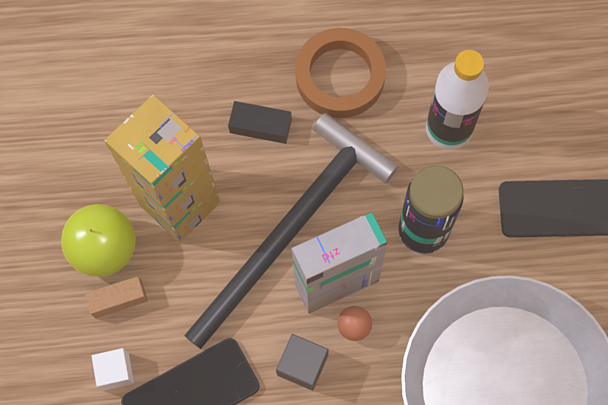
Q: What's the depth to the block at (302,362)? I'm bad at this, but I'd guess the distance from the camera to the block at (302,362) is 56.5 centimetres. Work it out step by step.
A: Real span ≈ 4.6 cm
Edges: (282, 353), (321, 370)
Span in the image = sqrt((321 - 282)^2 + (370 - 353)^2) = 43 px
Focal length ≈ 1040 px
Depth = focal length * real span / span in the image = 1040 * 4.6 / 43 = 111.3 cm
